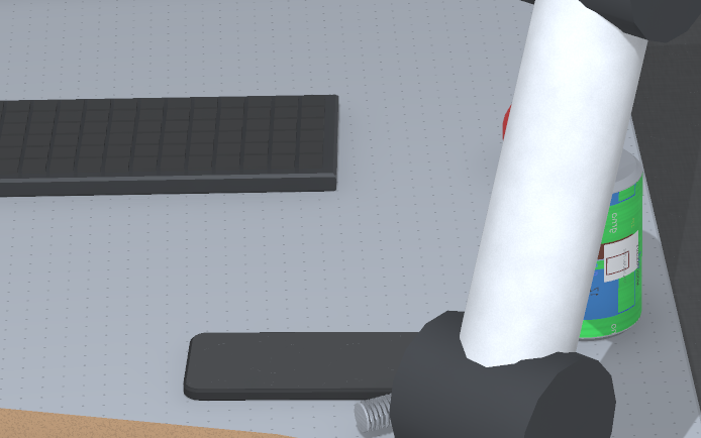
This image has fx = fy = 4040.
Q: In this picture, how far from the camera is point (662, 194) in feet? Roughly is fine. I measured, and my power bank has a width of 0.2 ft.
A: about 13 ft
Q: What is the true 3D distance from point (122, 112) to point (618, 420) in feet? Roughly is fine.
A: about 2 ft
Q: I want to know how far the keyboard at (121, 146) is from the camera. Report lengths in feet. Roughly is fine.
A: about 9 ft
